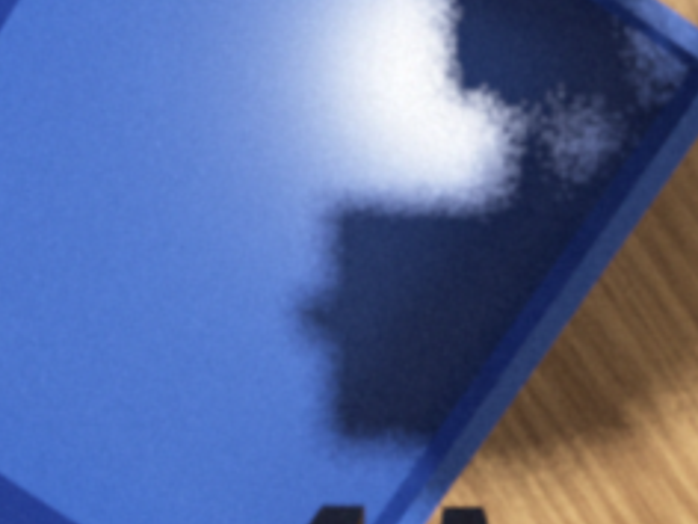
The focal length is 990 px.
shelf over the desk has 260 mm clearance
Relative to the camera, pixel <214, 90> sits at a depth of 277 mm.
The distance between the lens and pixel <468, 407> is 266 mm.
